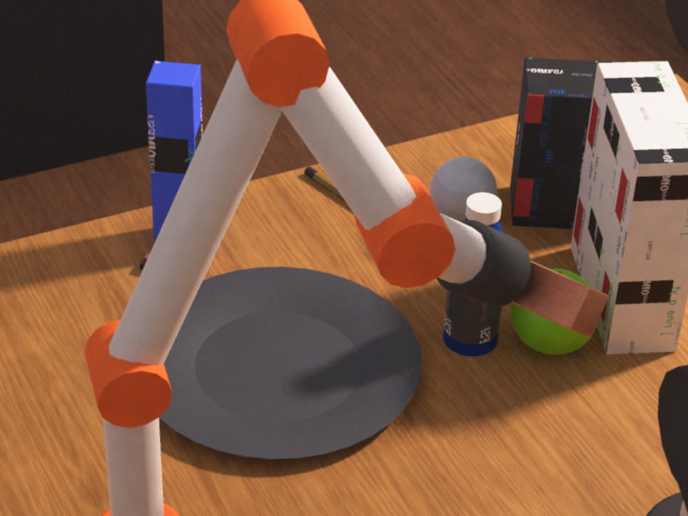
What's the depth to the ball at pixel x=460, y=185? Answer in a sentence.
The depth at the ball at pixel x=460, y=185 is 161.7 centimetres.
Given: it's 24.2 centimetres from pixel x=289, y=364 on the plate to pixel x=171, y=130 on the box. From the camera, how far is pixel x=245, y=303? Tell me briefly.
Pixel x=245, y=303 has a depth from the camera of 153.9 centimetres.
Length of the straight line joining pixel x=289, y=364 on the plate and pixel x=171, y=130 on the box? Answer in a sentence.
The straight-line distance between pixel x=289, y=364 on the plate and pixel x=171, y=130 on the box is 24.2 centimetres.
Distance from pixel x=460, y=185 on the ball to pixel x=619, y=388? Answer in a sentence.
The 3D distance between pixel x=460, y=185 on the ball and pixel x=619, y=388 comes to 26.8 centimetres.
